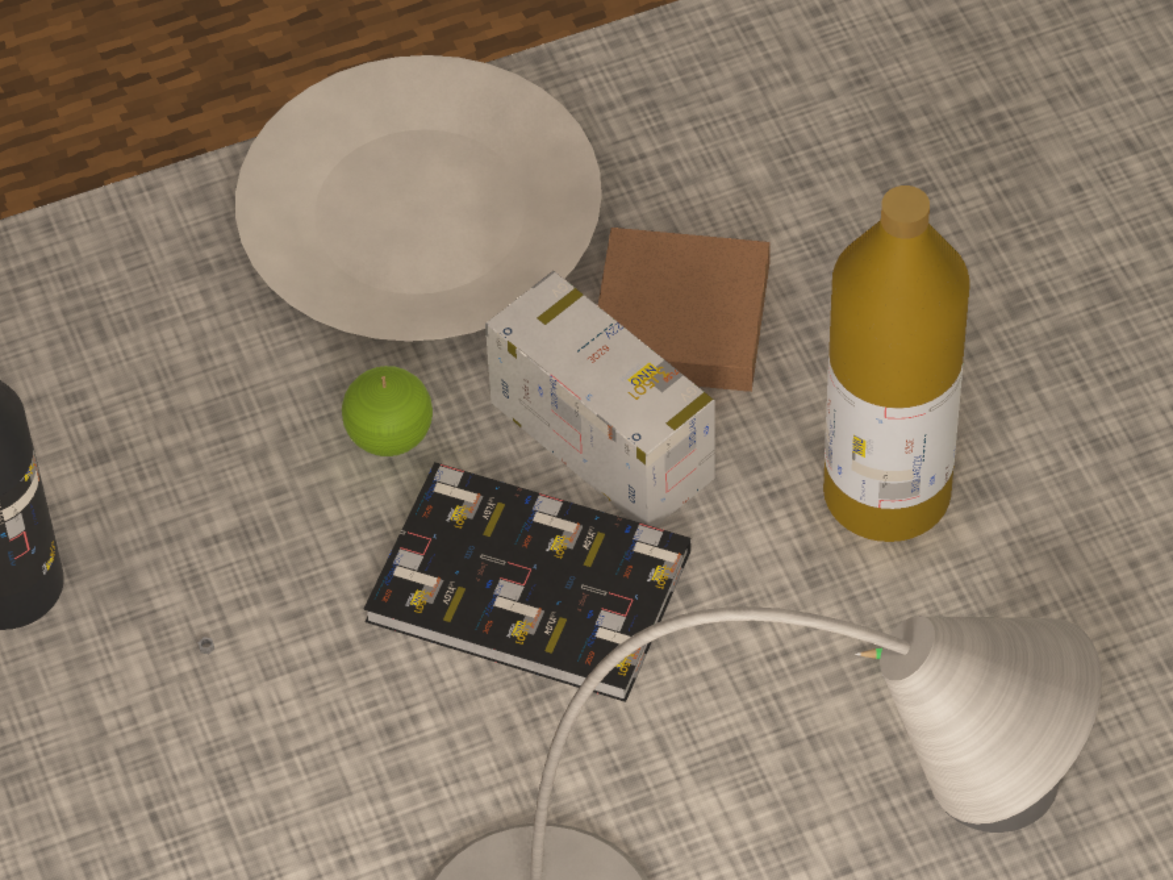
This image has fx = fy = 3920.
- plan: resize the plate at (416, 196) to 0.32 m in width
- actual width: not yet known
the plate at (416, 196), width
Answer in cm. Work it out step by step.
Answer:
Depth ≈ 282.1 cm
Opposite edges: (236, 197), (600, 197)
Span in pixels = 600 - 236 = 364 px
Actual span = depth * span in pixels / focal length = 282.1 * 364 / 3920 = 26.2 cm
